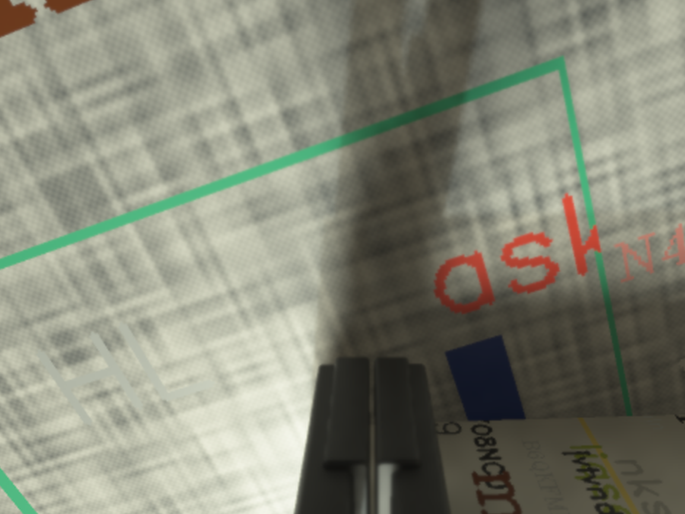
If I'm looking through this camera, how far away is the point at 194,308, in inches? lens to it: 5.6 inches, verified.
5.6 inches.
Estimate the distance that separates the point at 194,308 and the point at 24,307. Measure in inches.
Approximately 1.7 inches.
